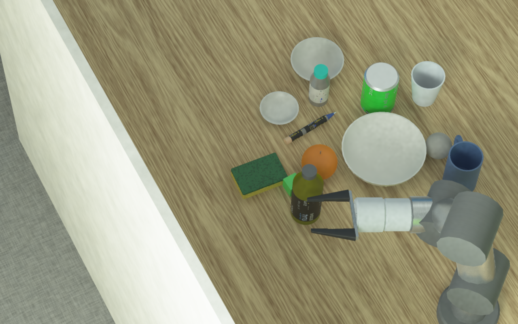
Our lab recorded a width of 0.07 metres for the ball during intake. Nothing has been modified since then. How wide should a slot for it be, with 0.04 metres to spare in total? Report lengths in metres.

0.11 metres

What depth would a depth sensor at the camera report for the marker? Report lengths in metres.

about 4.33 metres

